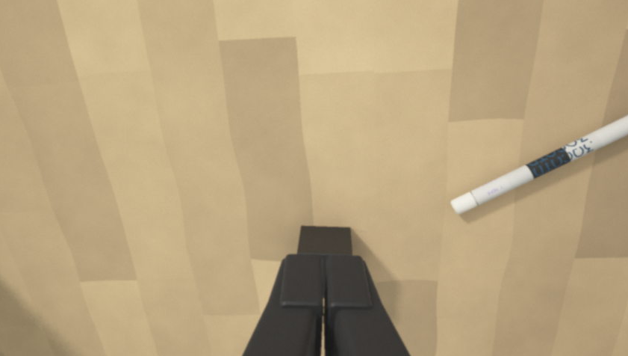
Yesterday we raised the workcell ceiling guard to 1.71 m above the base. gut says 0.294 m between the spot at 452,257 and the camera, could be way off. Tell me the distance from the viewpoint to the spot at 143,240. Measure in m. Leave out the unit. 0.268
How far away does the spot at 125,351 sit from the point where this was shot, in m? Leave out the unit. 0.31
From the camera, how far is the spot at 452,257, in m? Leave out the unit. 0.263
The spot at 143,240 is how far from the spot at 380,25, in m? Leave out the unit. 0.2
